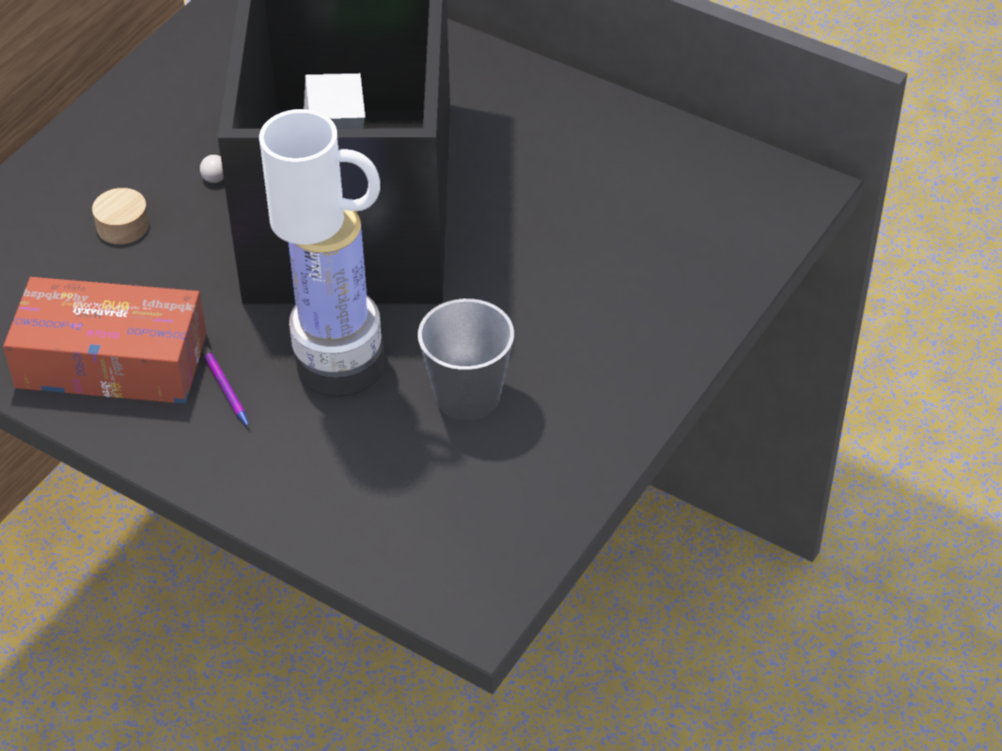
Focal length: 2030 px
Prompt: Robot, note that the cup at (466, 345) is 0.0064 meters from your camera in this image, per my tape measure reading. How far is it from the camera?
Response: About 1.93 meters, going by the photo. Is 0.0064 meters a typo?

